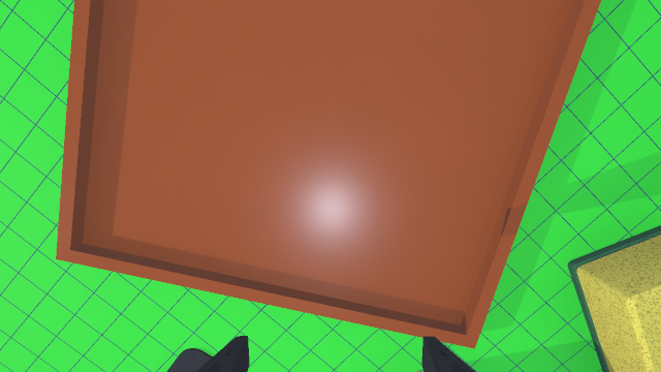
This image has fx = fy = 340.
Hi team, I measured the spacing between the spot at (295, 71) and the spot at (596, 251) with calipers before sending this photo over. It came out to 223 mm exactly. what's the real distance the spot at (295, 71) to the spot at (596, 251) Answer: 223 mm
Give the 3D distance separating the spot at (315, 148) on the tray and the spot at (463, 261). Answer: about 121 mm
